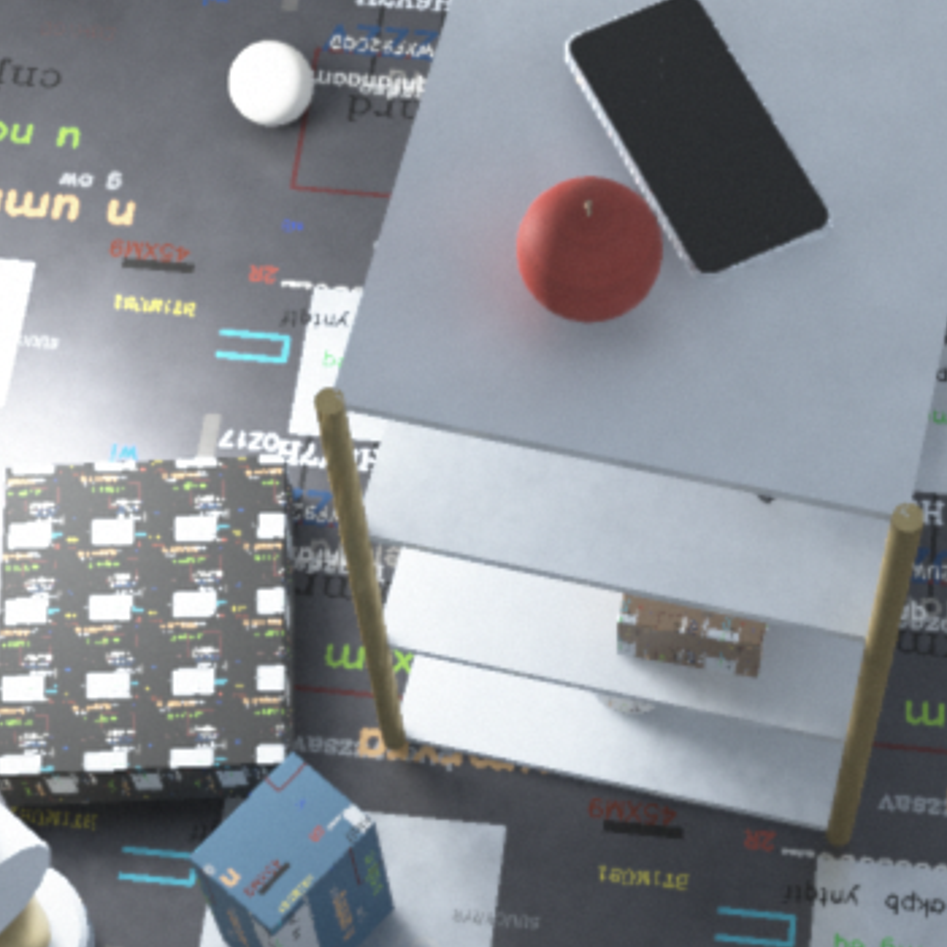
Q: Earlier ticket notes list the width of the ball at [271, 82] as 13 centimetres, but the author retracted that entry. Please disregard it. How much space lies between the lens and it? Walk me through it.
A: Physical size ≈ 5.5 cm
Edges: (231, 82), (312, 82)
Size in the image = 312 - 231 = 81 px
Focal length ≈ 2800 px
Depth = focal length × physical size / size in the image = 2800 × 5.5 / 81 = 190.1 cm
